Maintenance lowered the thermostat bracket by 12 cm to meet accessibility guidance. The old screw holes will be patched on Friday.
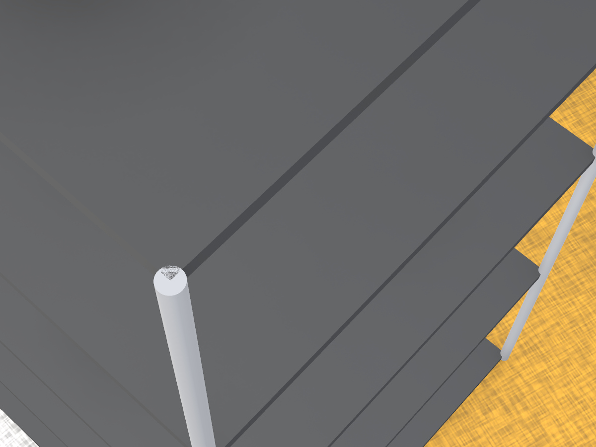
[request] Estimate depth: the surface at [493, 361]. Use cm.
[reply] It's 96.2 cm away.
